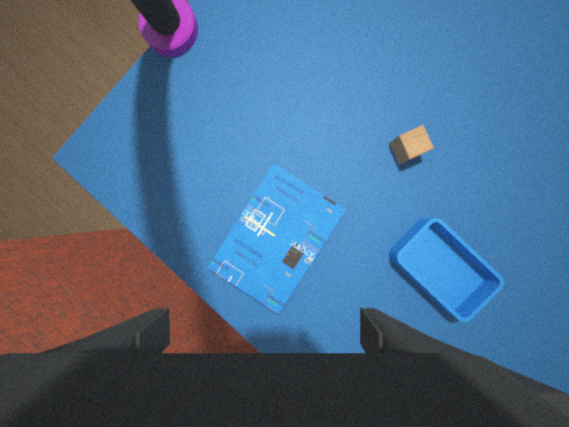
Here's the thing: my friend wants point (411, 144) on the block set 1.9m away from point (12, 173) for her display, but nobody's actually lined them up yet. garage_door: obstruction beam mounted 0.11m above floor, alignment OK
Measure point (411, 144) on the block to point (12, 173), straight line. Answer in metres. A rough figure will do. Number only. 1.97
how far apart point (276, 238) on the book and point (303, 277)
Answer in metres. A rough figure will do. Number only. 0.08
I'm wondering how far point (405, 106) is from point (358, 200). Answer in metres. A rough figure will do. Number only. 0.17
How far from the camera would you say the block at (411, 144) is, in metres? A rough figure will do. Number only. 0.36
